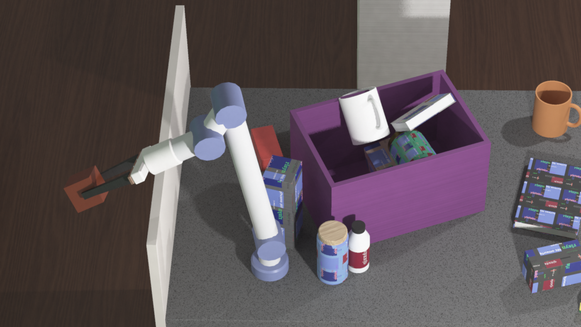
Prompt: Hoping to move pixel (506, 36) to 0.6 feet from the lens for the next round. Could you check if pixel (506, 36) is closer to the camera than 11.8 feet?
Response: no

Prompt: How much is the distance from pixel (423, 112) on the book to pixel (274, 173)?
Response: approx 1.2 feet

